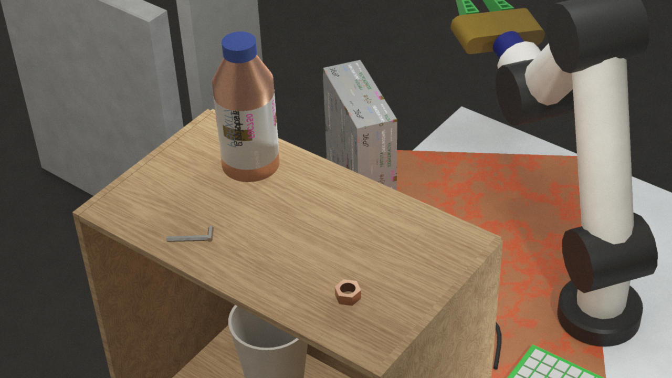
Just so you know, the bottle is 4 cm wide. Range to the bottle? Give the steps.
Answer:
Actual size ≈ 4.0 cm (as stated)
Edges: (215, 109), (275, 104)
Size in the image = √((275 - 215)² + (109 - 104)²) = 60 px
Focal length ≈ 1200 px
Depth = focal length × actual size / size in the image = 1200 × 4.0 / 60 = 80.0 cm
